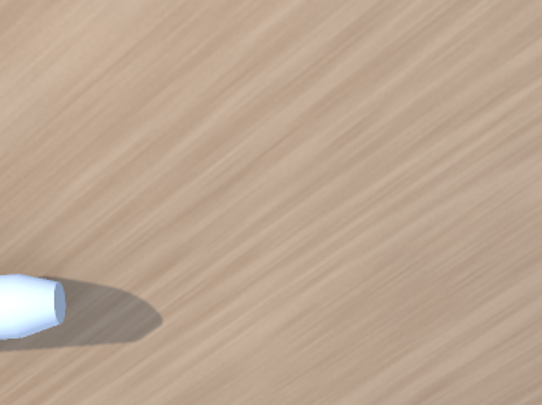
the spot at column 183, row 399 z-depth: 152 mm
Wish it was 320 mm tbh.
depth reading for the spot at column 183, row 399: 152 mm
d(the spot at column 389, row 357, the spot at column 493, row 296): 23 mm
